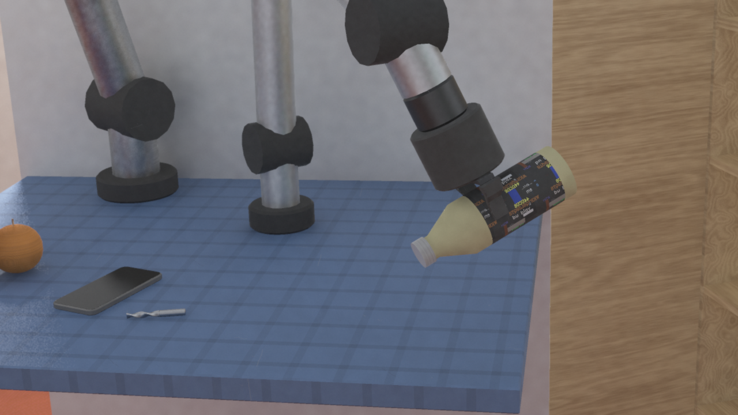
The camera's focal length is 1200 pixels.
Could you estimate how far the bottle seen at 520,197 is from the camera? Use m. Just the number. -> 1.25
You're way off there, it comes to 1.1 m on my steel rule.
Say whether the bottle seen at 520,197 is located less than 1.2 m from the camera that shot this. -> Yes.
